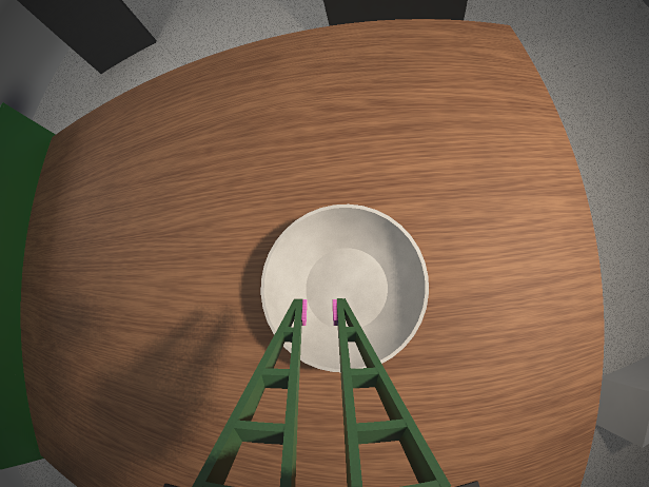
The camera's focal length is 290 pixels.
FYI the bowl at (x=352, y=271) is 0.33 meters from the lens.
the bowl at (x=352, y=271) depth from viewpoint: 0.33 meters
